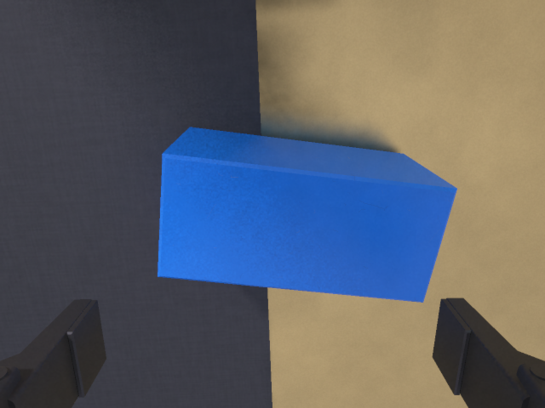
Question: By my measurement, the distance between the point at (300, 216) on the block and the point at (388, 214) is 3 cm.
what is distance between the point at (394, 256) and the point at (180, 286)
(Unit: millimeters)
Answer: 113

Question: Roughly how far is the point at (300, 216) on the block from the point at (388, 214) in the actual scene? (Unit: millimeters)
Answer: 30

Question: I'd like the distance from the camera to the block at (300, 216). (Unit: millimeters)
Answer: 134

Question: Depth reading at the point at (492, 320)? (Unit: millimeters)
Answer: 221

